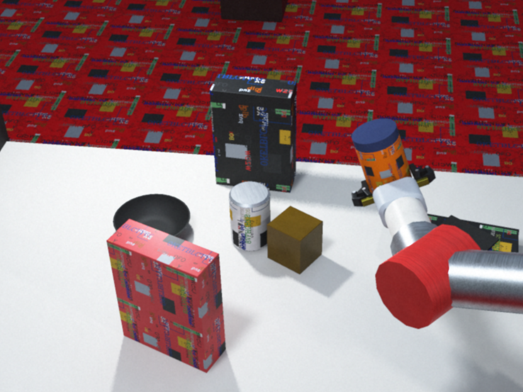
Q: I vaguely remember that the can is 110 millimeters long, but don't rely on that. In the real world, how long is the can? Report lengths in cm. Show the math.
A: Depth ≈ 153.5 cm
Edges: (249, 182), (249, 250)
Span in the image = 250 - 182 = 68 px
Focal length ≈ 850 px
Physical span = depth · span in the image / focal length = 153.5 · 68 / 850 = 12.3 cm
